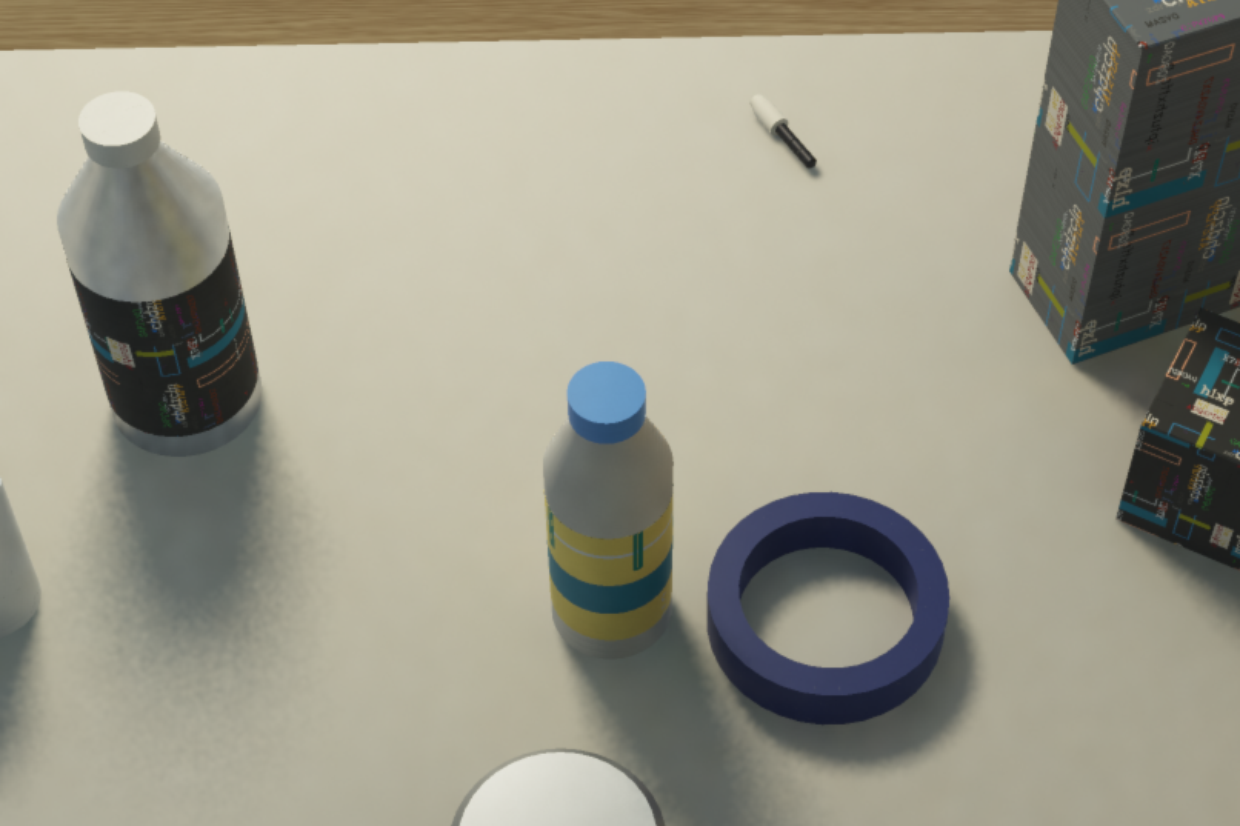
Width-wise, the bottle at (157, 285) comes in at 67 mm.
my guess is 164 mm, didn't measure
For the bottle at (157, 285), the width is 67 mm.
